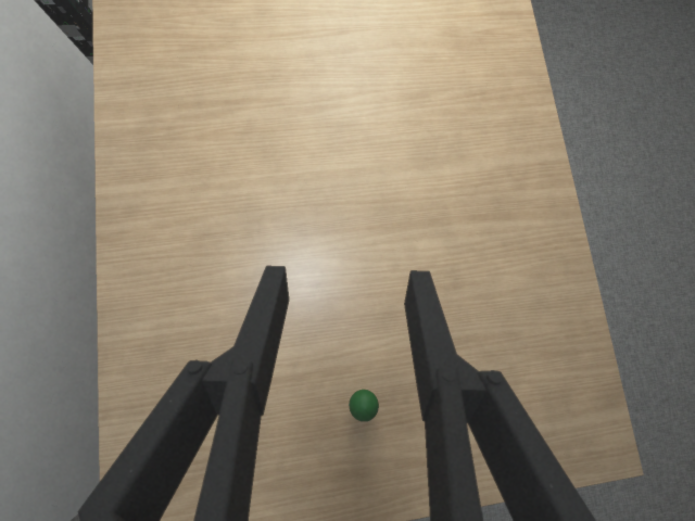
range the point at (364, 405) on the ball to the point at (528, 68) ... 60.5 cm
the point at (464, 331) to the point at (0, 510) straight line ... 69.4 cm
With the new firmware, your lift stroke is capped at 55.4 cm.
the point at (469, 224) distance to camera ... 51.6 cm
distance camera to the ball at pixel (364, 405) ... 42.4 cm
